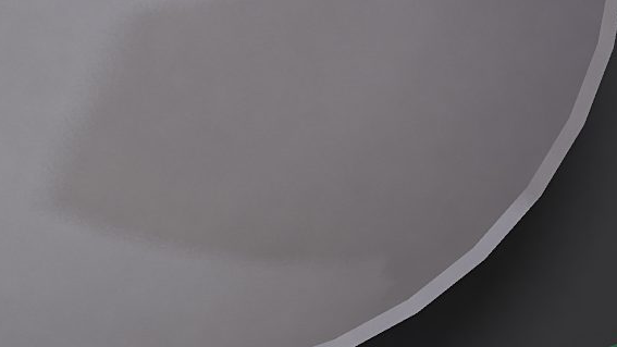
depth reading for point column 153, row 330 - 34.1 inches
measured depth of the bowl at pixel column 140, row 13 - 35.4 inches
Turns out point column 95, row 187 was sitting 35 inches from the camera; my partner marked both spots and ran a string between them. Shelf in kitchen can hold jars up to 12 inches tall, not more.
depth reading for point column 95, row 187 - 35 inches
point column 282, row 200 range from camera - 34.9 inches
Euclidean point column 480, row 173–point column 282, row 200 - 1.6 inches
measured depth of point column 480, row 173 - 34.3 inches
